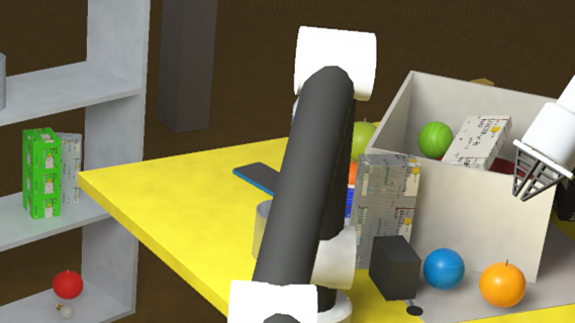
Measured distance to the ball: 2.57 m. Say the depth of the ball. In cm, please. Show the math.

Depth: about 257.0 cm (given)
No estimate is needed, so the answer is 257.0 cm.
